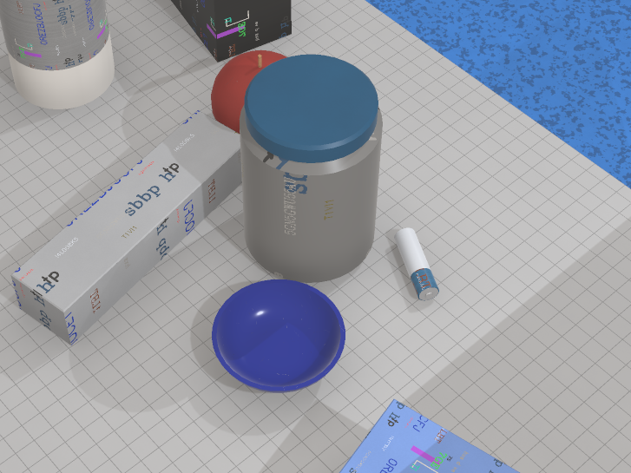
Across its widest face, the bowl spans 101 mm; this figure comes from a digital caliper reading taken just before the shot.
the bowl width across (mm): 101
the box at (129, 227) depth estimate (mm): 1031
